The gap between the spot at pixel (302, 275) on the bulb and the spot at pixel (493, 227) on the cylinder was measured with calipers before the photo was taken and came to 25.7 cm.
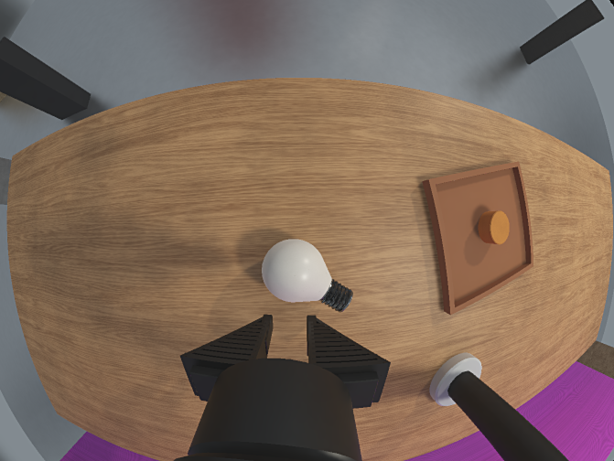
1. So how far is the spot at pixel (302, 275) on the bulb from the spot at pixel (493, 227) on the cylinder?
Straight-line distance, the spot at pixel (302, 275) on the bulb to the spot at pixel (493, 227) on the cylinder: 25.7 cm.
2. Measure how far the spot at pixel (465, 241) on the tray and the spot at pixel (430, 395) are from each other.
From the spot at pixel (465, 241) on the tray to the spot at pixel (430, 395) it is 24.6 cm.
